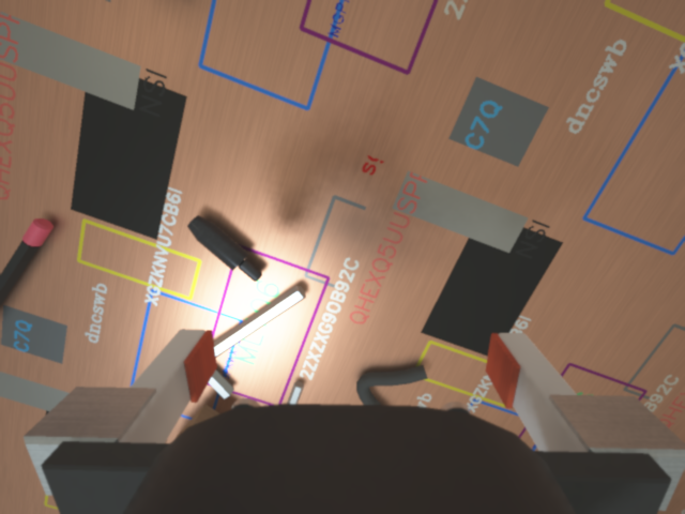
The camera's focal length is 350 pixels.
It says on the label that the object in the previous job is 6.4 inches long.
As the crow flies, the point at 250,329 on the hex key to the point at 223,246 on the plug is 1.7 inches.
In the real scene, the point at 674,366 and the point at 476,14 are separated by 7.5 inches, point to point.
